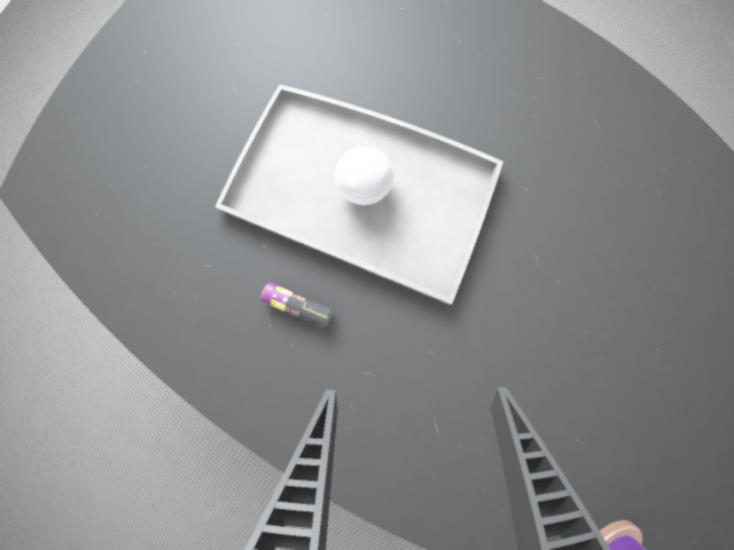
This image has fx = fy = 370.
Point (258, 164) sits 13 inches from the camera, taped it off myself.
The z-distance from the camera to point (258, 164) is 13 inches.
